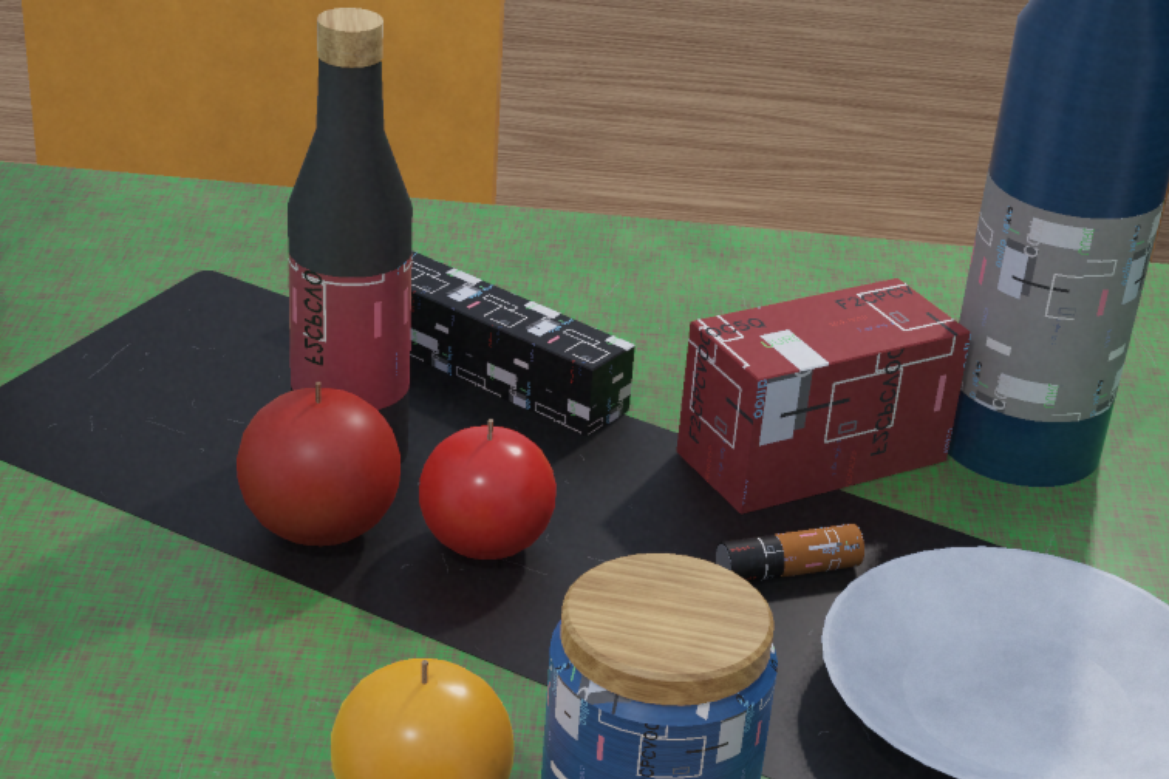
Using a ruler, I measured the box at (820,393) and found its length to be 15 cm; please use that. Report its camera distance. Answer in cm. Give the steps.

Real size = 15.0 cm (given)
Opposite edges: (680, 425), (964, 365)
Size in the image = sqrt((964 - 680)**2 + (425 - 365)**2) = 290 px
Focal length ~ 2050 px
Distance from the camera = focal length * real size / size in the image = 2050 * 15.0 / 290 = 106.0 cm
